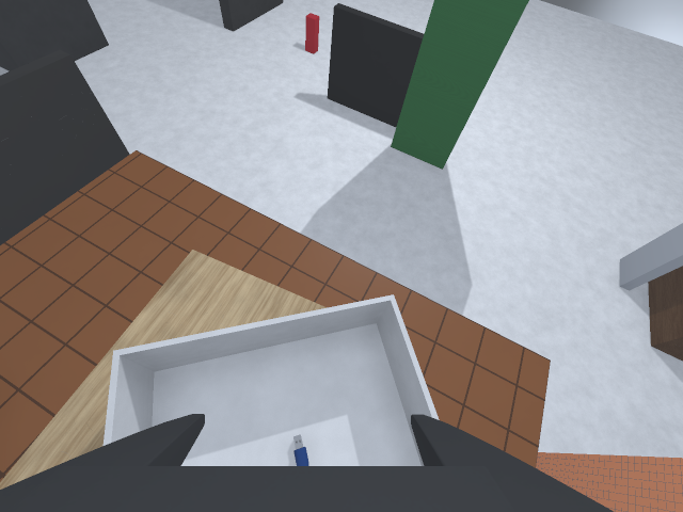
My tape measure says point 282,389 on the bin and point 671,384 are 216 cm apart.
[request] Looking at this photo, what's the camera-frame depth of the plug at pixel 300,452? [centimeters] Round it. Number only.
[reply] 41
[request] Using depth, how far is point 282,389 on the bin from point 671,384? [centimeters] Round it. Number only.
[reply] 216
